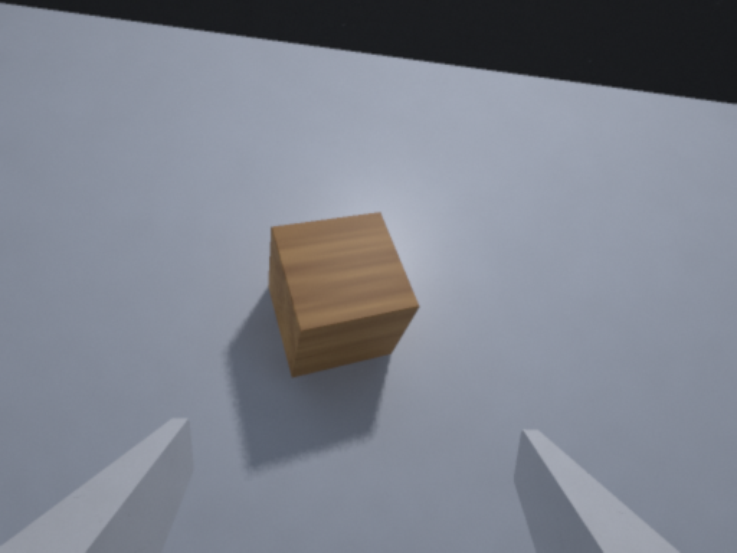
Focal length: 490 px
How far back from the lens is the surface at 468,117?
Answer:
311 mm
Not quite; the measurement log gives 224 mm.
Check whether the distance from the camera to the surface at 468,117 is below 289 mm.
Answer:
yes
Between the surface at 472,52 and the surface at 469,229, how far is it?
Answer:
371 mm
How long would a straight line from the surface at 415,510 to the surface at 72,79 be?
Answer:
196 mm
